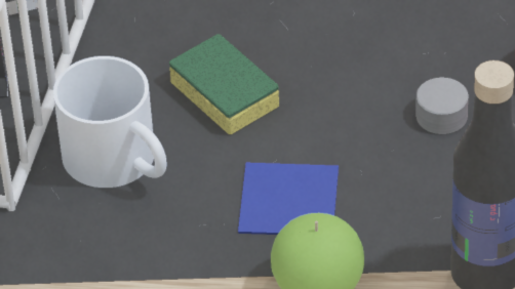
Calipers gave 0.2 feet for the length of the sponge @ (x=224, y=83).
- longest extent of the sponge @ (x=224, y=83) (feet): 0.2
